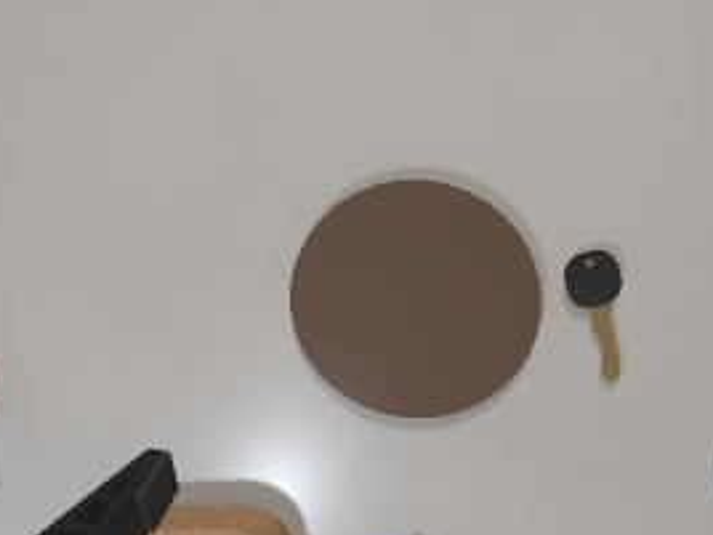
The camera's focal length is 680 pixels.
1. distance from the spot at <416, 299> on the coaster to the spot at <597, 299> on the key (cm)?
6.2
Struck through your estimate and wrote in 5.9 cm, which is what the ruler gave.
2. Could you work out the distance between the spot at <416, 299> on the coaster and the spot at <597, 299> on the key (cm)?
5.9
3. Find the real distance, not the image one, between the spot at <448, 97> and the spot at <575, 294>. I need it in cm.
7.5
